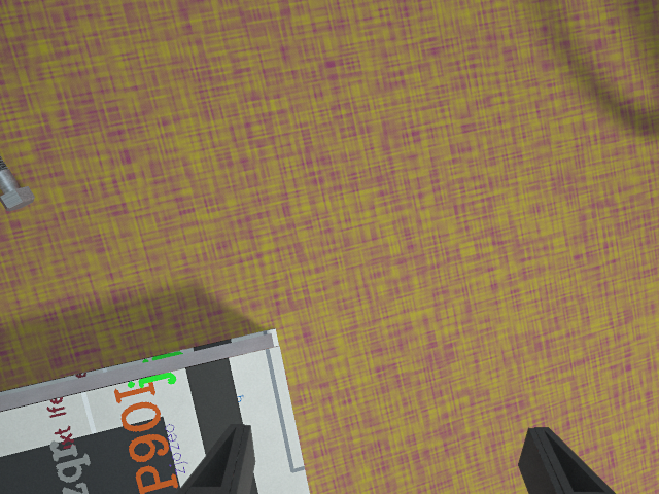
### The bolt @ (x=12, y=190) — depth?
approximately 162 millimeters

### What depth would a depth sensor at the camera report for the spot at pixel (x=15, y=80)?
approximately 167 millimeters

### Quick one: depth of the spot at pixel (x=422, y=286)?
approximately 202 millimeters

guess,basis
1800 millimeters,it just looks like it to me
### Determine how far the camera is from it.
approximately 202 millimeters

